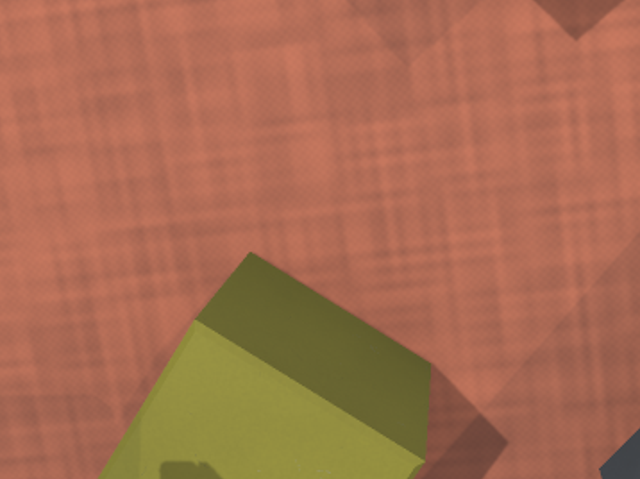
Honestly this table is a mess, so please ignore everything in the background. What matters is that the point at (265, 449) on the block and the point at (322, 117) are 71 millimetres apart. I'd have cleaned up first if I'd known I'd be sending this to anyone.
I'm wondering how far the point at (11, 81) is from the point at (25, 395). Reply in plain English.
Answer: Going straight from the point at (25, 395) to the point at (11, 81) covers 73 millimetres.
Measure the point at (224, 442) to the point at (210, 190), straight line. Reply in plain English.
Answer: As the crow flies, the point at (224, 442) to the point at (210, 190) is 61 millimetres.
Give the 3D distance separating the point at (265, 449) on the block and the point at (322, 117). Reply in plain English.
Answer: Between the point at (265, 449) on the block and the point at (322, 117), the distance is 71 millimetres.
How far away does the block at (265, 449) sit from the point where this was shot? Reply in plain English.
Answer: Seen from the camera, the block at (265, 449) lies at a depth of 165 millimetres.
